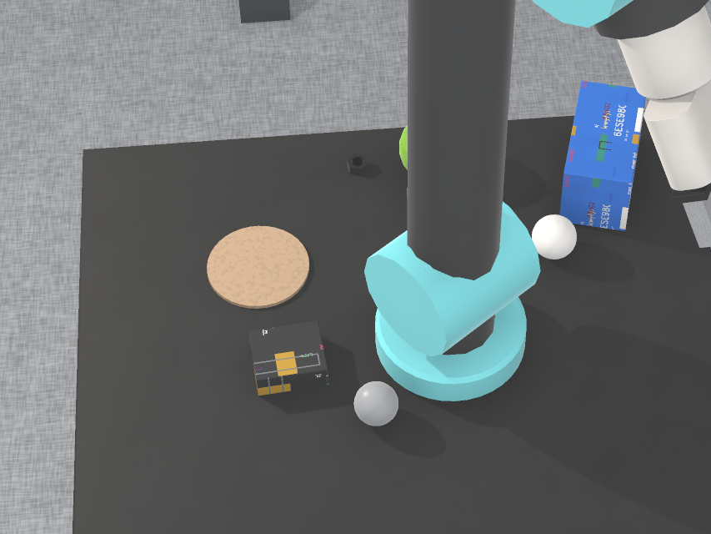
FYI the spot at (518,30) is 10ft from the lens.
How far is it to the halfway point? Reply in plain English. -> That would be 5ft.
